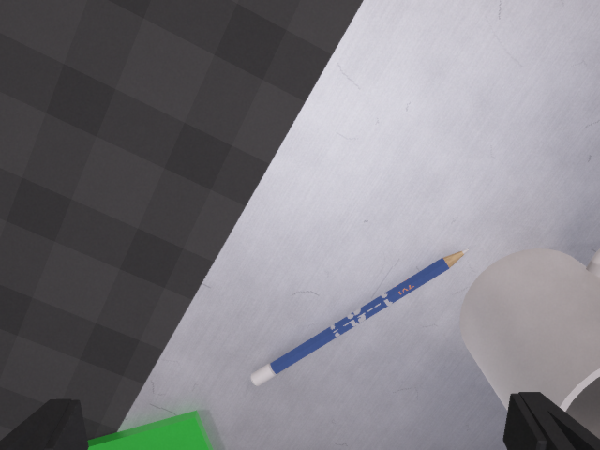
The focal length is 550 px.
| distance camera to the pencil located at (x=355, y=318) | 11 inches |
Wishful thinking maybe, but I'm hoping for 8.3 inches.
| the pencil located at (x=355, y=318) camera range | 11 inches |
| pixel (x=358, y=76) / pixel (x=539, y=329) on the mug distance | 5.3 inches |
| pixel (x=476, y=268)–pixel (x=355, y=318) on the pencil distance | 2.7 inches |
